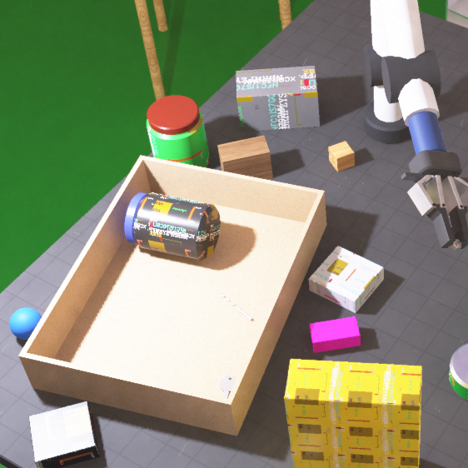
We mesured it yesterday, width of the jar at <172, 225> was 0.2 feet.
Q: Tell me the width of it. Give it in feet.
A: 0.2 feet
